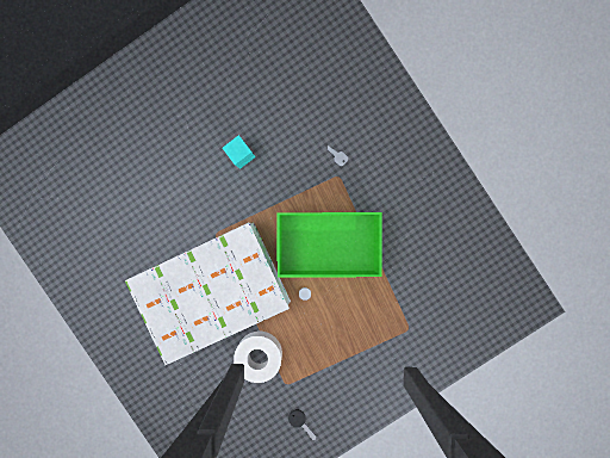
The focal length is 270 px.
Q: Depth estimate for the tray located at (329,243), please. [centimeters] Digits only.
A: 42.4
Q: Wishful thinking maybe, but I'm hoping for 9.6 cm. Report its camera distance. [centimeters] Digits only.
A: 42.4
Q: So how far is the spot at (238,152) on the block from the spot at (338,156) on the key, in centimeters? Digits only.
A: 15
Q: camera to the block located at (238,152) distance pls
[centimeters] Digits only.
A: 39.5
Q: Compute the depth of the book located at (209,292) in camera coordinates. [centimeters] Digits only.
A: 39.5
